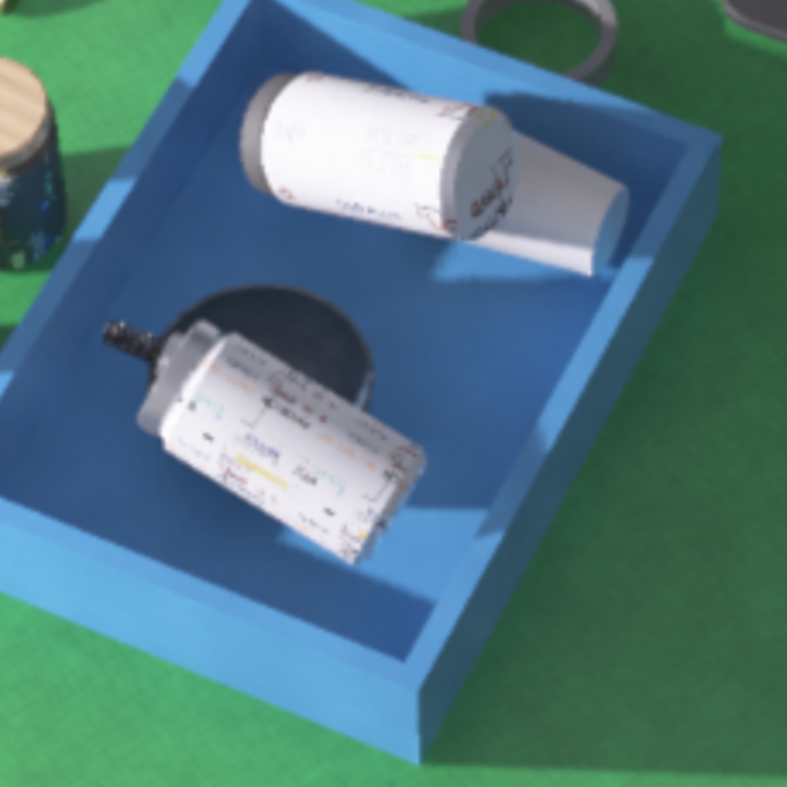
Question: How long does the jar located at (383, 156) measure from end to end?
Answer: 0.16 m.

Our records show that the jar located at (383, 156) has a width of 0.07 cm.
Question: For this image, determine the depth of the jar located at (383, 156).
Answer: 2.74 m.

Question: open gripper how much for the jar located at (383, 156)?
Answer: 0.07 cm can't be right. It looks like about 0.07 m.

